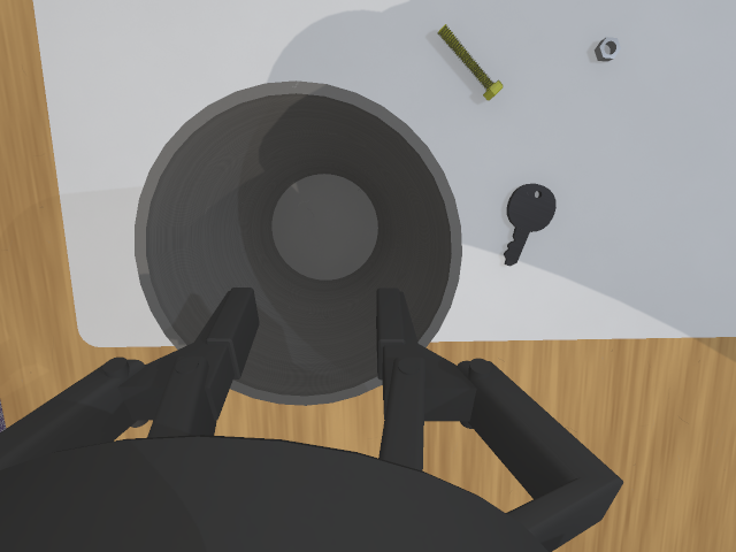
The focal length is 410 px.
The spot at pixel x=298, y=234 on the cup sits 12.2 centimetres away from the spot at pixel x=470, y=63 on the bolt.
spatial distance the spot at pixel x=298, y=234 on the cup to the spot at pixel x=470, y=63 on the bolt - 12.2 centimetres
